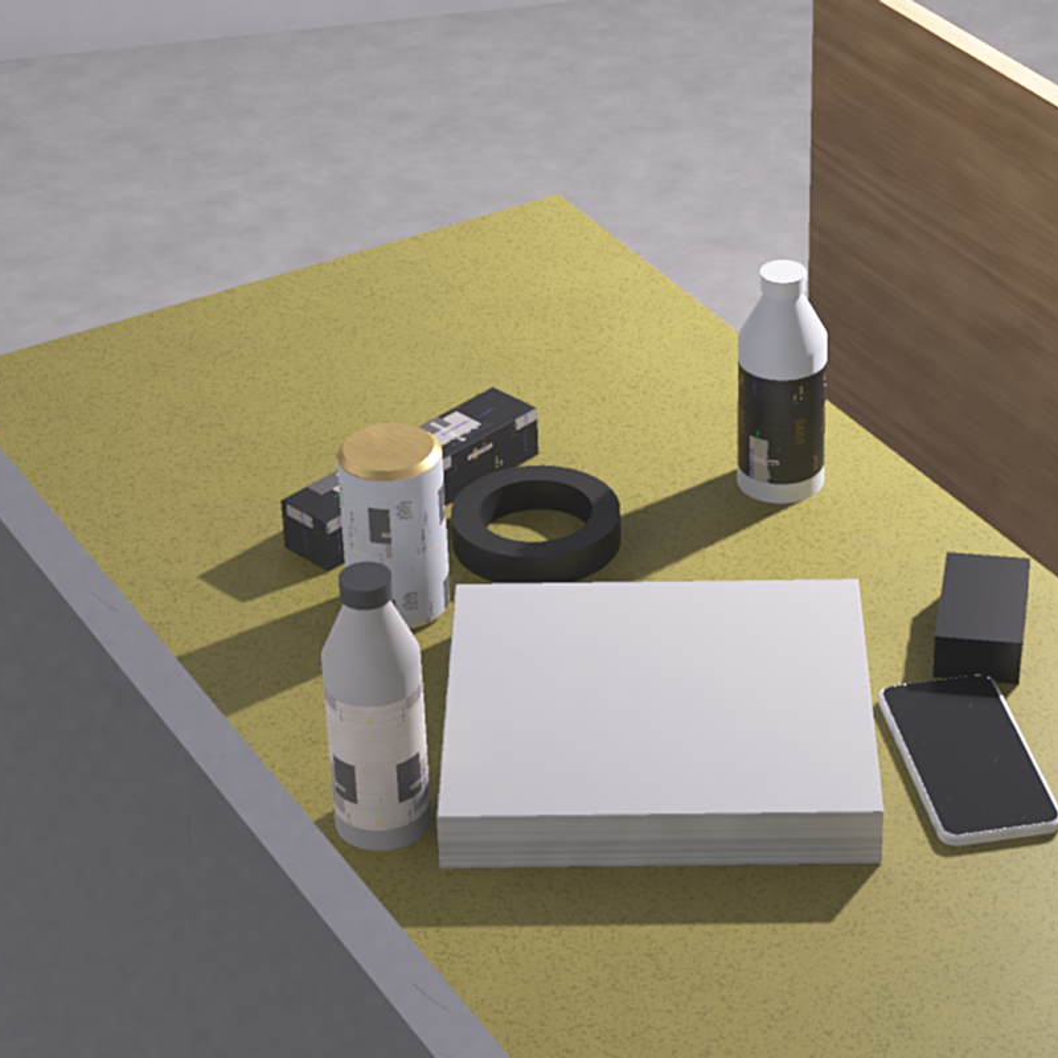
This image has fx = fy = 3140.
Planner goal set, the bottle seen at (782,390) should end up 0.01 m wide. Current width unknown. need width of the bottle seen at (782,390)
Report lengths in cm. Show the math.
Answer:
Distance from the camera ~ 209.9 cm
Opposite edges: (738, 382), (825, 382)
Apparent size = 825 - 738 = 87 px
Actual size = distance from the camera * apparent size / focal length = 209.9 * 87 / 3140 = 5.8 cm
